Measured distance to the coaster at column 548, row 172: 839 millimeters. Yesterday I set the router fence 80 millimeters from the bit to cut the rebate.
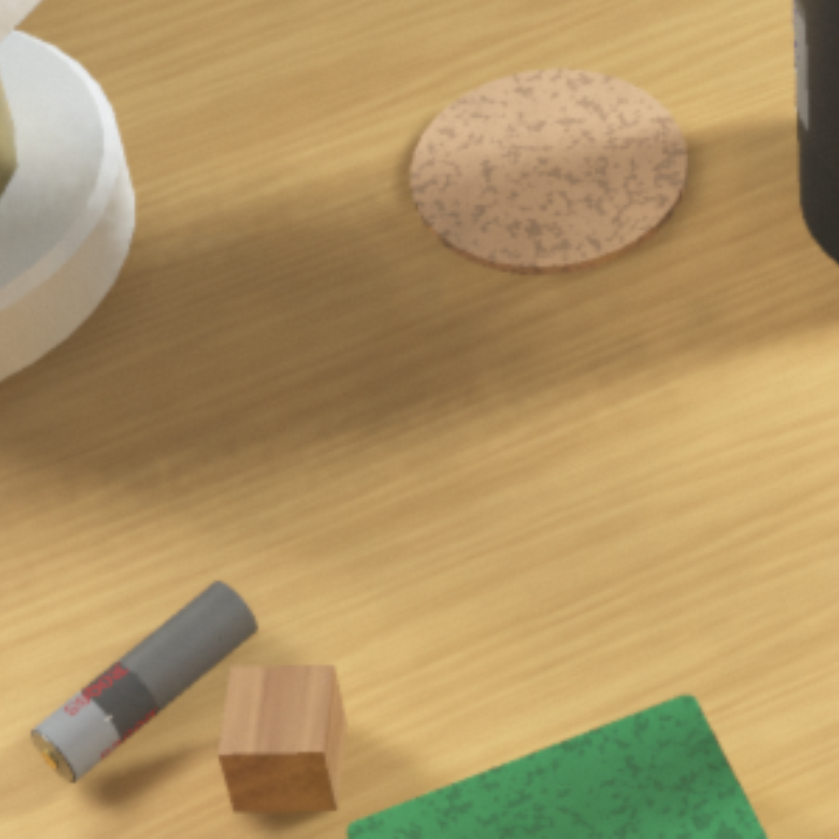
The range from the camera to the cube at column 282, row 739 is 691 millimeters.
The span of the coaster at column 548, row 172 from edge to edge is 73 millimeters.
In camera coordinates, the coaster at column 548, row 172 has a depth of 839 millimeters.
